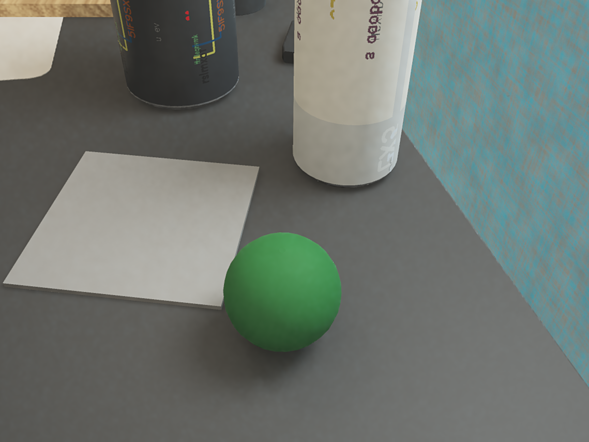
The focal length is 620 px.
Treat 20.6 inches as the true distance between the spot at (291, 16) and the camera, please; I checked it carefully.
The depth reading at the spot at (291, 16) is 20.6 inches.
